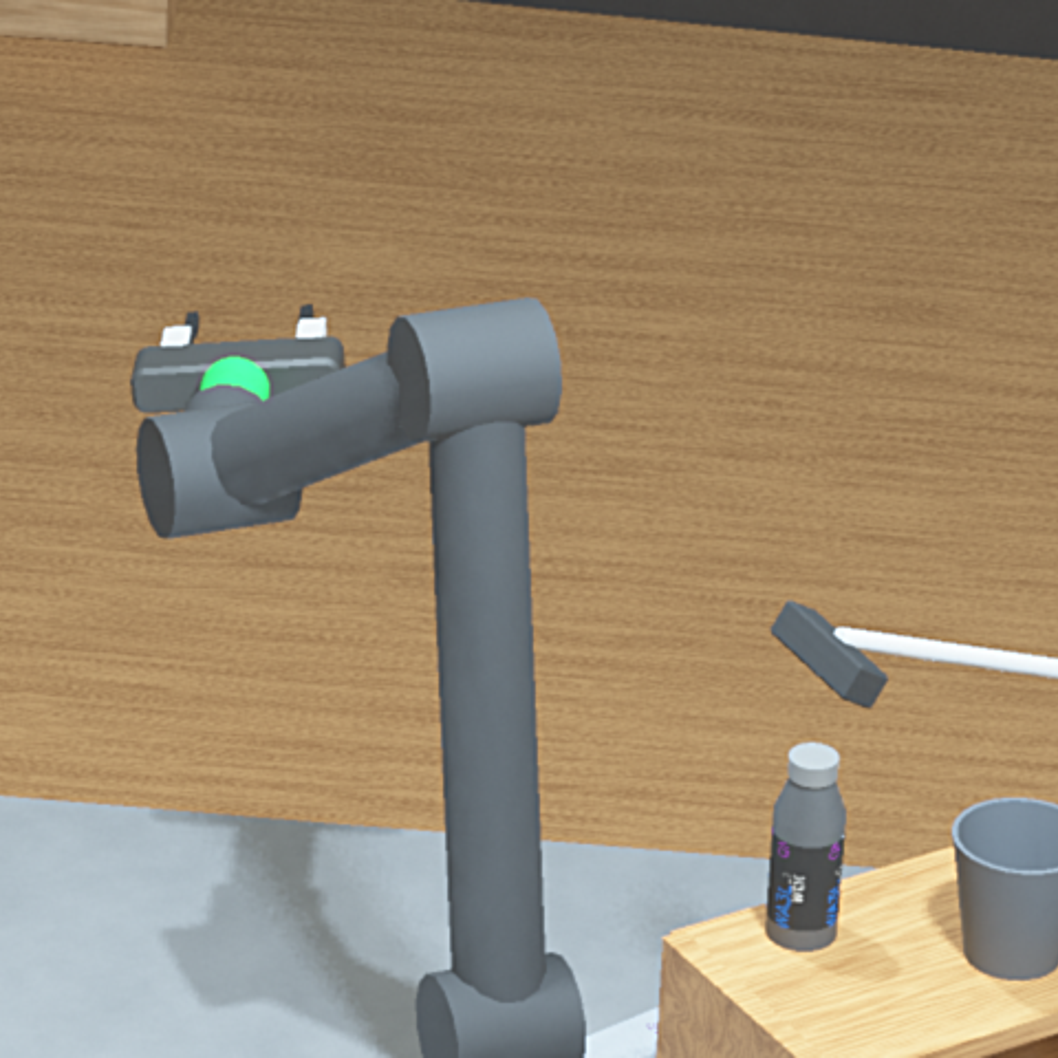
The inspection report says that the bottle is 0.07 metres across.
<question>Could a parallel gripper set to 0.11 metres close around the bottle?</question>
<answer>Yes</answer>
